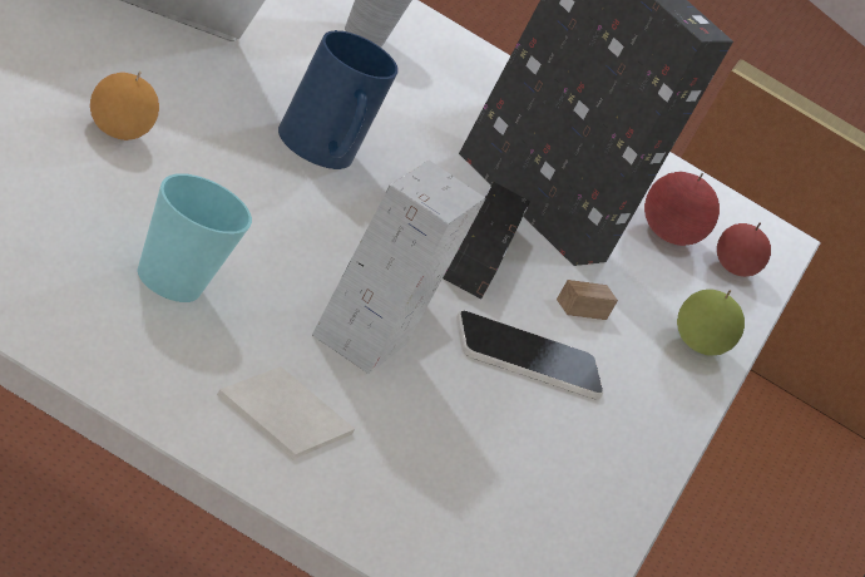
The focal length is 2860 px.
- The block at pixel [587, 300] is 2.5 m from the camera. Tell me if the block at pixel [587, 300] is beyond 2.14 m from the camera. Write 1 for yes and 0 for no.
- 1
